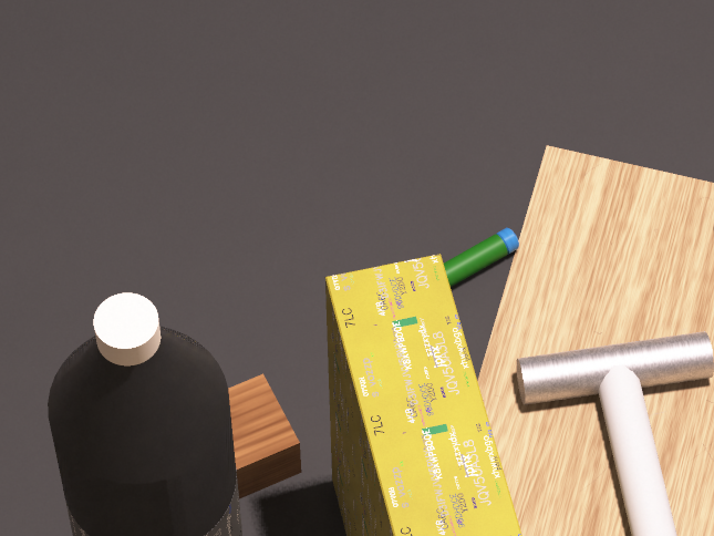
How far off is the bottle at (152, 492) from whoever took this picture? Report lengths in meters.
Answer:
1.4
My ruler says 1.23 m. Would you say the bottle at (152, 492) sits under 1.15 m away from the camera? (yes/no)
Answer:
no
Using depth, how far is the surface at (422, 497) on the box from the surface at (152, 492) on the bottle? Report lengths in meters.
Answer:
0.11
